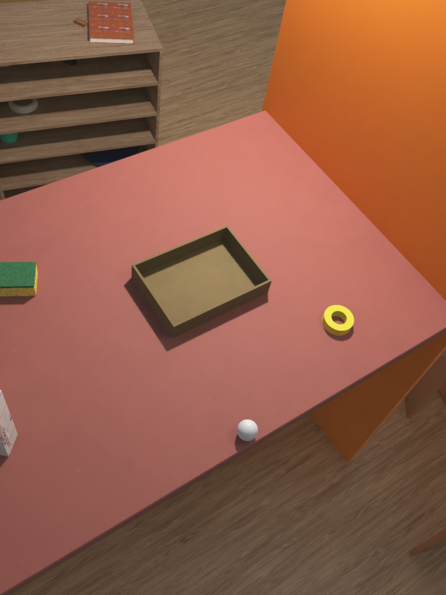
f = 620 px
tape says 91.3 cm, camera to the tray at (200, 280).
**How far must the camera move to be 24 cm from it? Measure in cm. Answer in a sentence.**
Going by the figure you gave, it's 67.3 cm.

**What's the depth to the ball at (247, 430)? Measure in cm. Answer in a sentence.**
The camera is 76.5 cm from the ball at (247, 430).

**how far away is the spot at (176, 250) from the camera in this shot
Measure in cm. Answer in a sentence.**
The camera is 91.2 cm from the spot at (176, 250).

